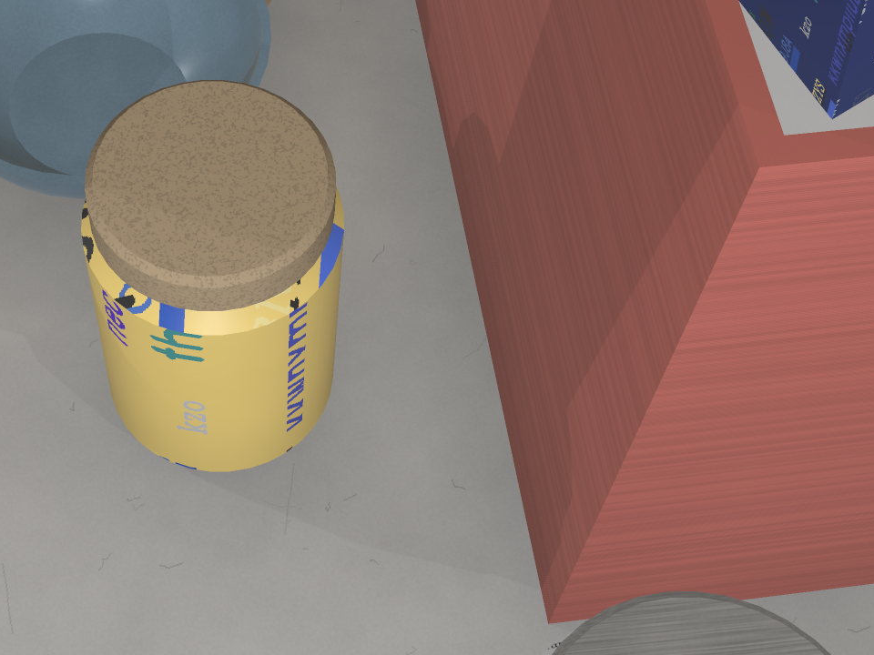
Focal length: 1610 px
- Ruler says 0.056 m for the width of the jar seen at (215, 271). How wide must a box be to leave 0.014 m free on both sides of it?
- 0.084 m
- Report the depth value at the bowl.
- about 0.478 m
